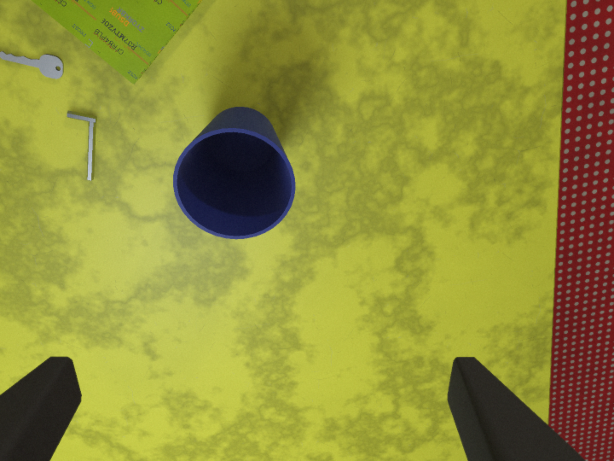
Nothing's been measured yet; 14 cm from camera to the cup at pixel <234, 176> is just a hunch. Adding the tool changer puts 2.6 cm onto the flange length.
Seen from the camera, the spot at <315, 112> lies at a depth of 46.4 cm.
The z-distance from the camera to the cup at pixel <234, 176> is 47.6 cm.
